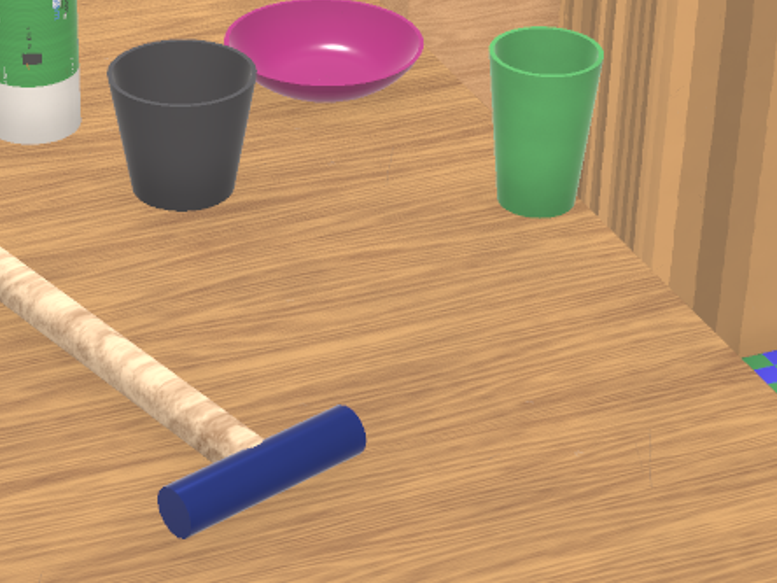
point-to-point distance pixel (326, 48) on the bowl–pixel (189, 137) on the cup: 0.24 meters
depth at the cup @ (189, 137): 1.37 meters
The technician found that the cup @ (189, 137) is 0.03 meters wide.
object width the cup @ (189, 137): 0.03 meters
